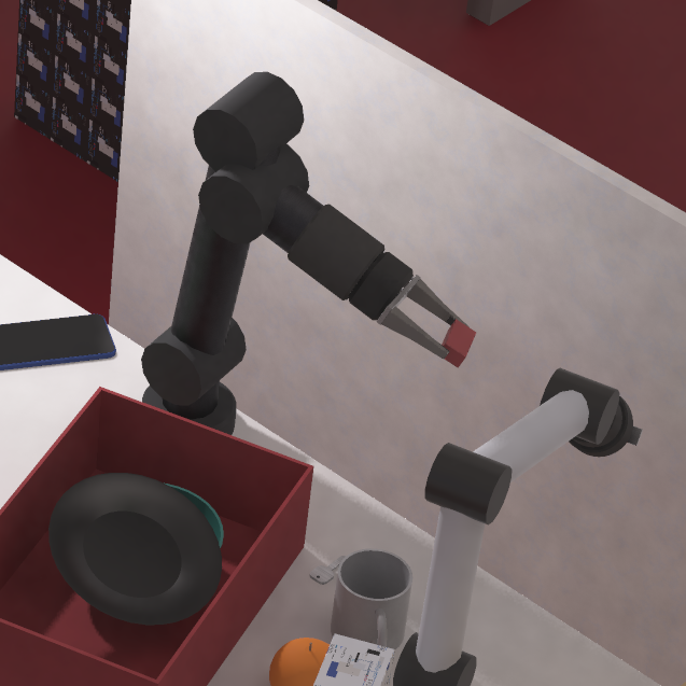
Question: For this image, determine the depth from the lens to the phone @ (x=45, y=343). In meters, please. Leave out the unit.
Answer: 4.27

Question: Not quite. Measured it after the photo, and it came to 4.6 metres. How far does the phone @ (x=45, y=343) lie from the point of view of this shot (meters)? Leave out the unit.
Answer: 4.6

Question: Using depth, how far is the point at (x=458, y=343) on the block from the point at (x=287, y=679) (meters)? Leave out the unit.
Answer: 0.43

